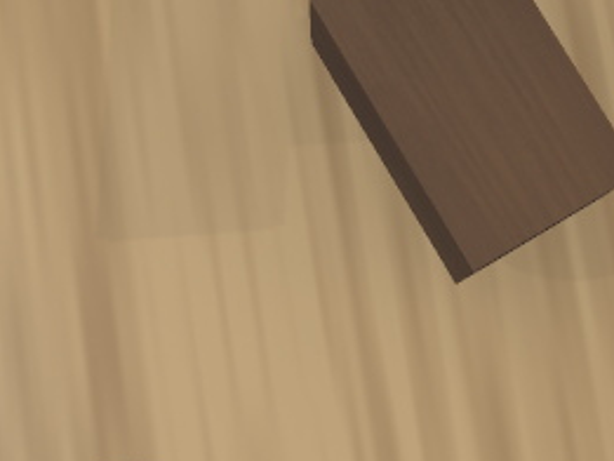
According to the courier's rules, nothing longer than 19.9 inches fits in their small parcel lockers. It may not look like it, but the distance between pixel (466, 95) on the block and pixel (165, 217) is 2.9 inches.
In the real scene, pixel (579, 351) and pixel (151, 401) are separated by 3.7 inches, point to point.
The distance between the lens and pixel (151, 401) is 9.6 inches.
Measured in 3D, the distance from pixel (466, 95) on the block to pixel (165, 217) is 2.9 inches.
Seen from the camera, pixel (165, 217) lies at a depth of 9.8 inches.
